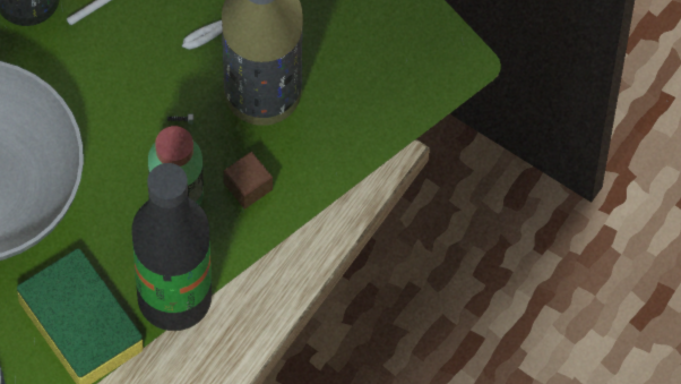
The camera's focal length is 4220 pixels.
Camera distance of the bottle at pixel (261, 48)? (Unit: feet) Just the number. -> 10.9
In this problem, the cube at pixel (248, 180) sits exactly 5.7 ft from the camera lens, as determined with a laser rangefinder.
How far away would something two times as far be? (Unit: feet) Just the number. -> 11.4
